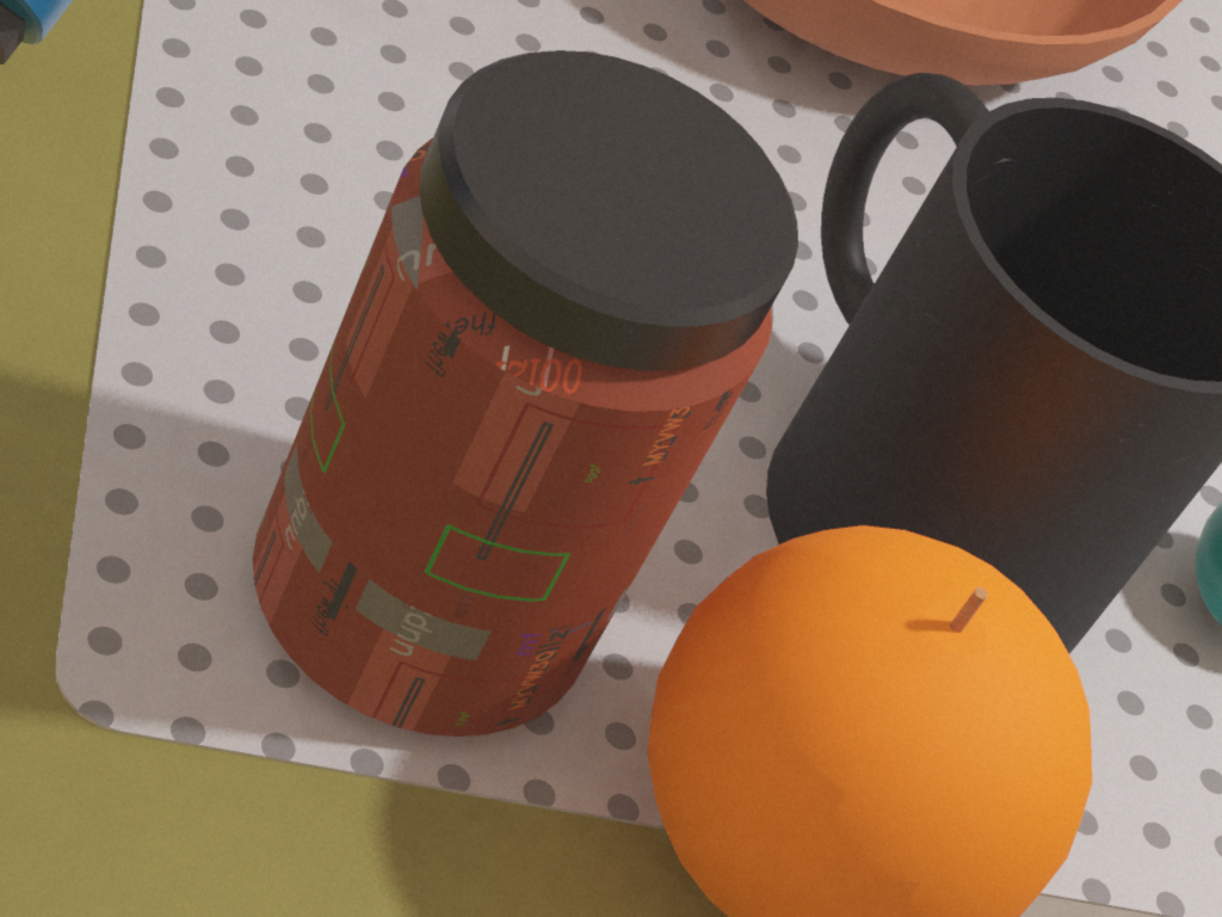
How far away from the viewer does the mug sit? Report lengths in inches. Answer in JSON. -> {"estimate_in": 20.3}
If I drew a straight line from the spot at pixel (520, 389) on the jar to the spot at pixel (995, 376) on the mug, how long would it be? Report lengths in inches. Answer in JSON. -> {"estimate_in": 4.7}
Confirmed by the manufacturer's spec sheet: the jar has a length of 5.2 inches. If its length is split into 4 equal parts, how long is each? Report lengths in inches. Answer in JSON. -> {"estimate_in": 1.3}
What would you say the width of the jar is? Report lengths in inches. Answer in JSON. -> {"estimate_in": 2.7}
